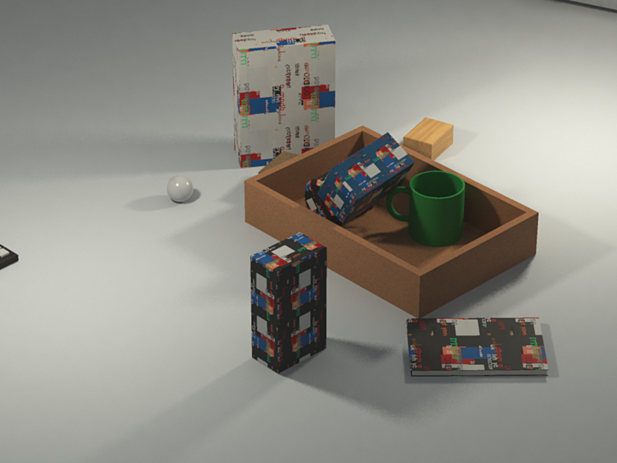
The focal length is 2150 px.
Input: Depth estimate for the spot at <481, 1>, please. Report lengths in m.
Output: 4.08 meters
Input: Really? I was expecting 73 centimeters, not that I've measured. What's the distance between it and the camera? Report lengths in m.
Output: 4.08 meters
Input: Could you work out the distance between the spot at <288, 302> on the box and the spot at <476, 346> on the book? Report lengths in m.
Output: 0.29 meters
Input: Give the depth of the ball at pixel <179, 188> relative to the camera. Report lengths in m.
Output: 3.42 meters
